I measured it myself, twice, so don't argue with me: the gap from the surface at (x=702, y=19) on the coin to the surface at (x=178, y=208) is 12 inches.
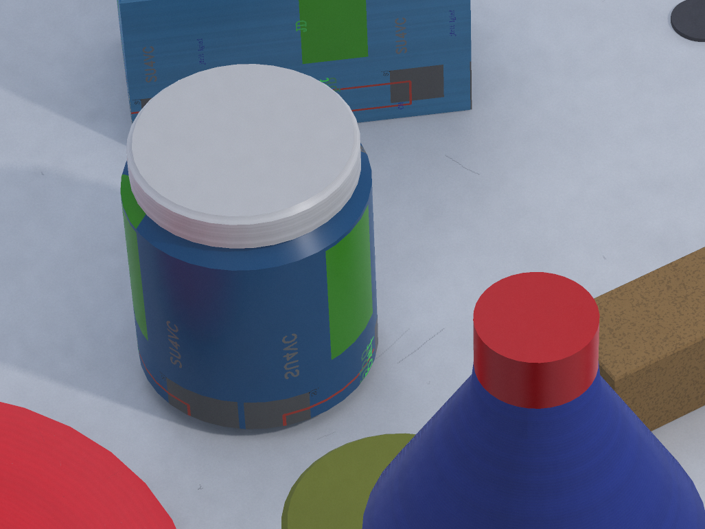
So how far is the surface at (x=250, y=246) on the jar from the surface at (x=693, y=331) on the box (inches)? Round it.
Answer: 6 inches.
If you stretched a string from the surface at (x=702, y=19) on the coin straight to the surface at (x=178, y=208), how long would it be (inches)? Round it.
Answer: 12 inches.
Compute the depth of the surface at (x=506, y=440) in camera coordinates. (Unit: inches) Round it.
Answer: 33 inches.
